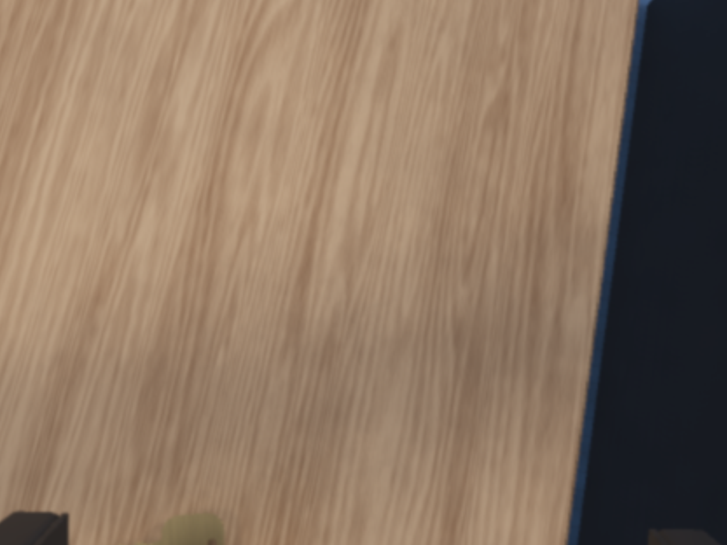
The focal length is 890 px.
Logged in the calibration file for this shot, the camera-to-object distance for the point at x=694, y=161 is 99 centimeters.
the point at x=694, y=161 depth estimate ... 99 centimeters
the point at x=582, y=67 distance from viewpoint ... 37 centimeters
